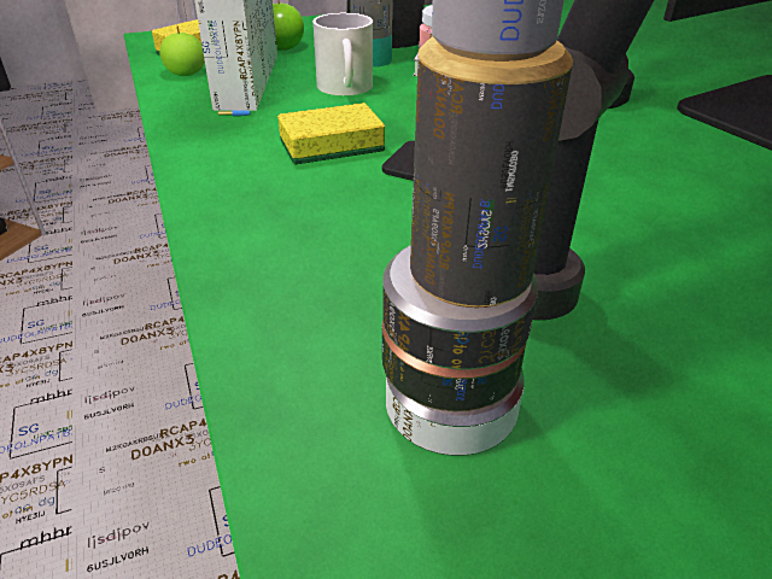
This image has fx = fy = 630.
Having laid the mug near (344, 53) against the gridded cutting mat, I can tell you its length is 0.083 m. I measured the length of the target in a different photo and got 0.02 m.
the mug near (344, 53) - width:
0.053 m
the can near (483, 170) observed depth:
0.196 m
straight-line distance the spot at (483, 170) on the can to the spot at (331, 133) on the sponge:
0.31 m
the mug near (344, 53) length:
0.083 m
